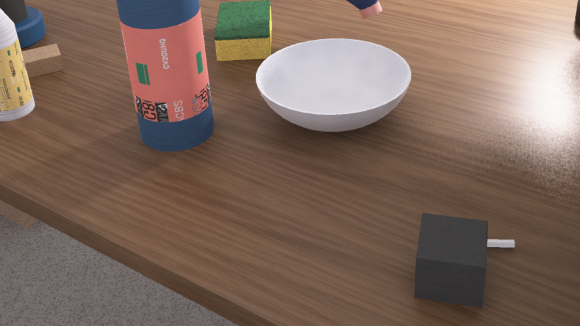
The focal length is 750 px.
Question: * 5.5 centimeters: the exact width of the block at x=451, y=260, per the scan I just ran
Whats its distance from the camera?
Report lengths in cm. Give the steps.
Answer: True span: about 5.5 cm (given)
Edges: (416, 256), (486, 264)
Span in the image = sqrt((486 - 416)^2 + (264 - 256)^2) = 70 px
Distance = focal length * true span / span in the image = 750 * 5.5 / 70 = 58.9 cm
